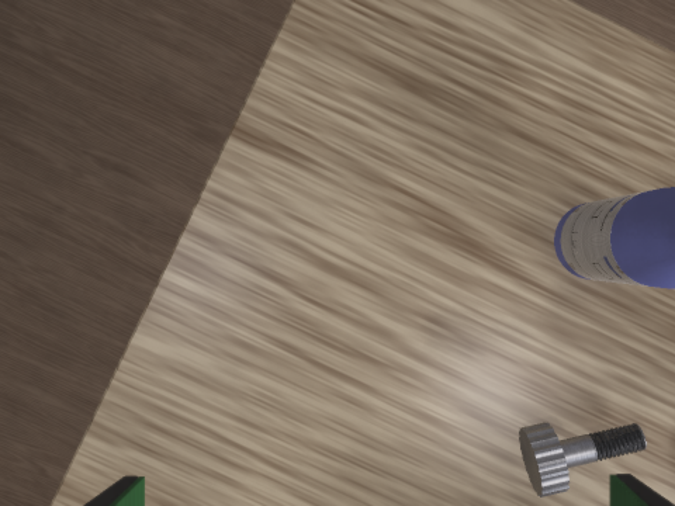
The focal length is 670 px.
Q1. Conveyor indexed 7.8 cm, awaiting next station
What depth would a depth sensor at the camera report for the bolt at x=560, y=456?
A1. Roughly 44.4 cm.

